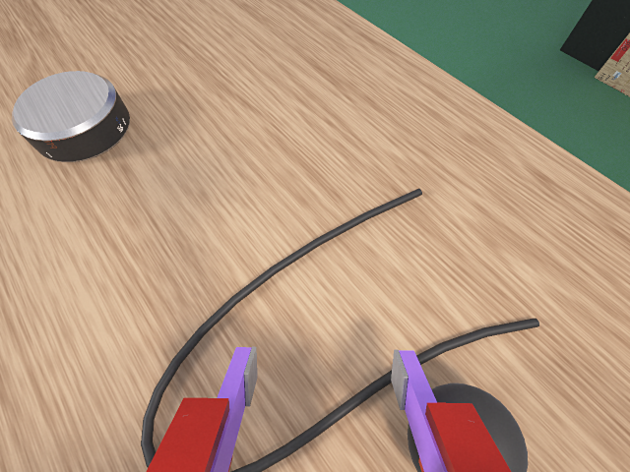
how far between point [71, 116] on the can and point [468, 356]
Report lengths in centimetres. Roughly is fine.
36 cm.

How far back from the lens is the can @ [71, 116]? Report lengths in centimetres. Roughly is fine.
28 cm.

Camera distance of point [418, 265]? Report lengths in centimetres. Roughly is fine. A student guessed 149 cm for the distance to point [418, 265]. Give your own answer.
26 cm.

